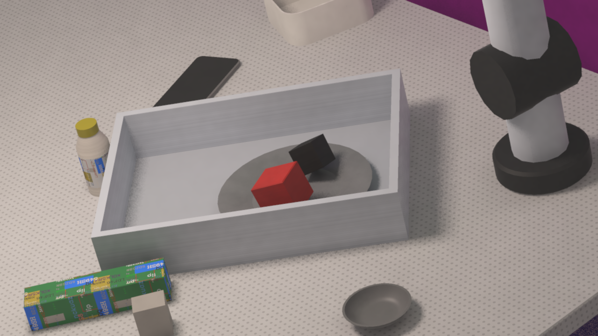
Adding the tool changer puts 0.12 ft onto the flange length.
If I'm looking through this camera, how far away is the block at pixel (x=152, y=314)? 9.6 ft.
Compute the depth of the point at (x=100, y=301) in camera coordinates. 9.8 ft.
